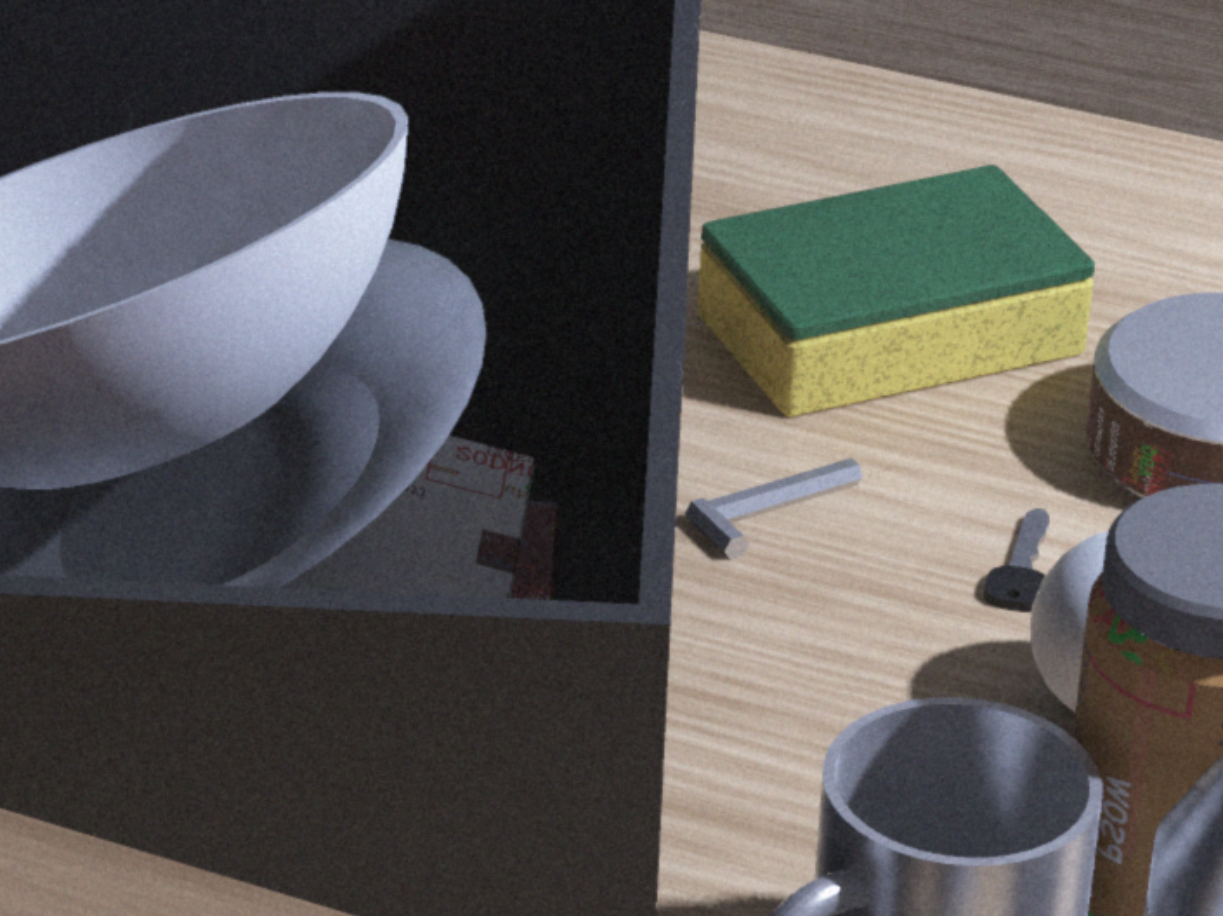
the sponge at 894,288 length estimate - 12.1 centimeters
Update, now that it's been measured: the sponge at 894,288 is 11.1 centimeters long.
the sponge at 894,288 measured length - 11.1 centimeters
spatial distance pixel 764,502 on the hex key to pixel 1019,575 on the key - 7.5 centimeters
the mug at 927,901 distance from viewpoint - 96.5 centimeters
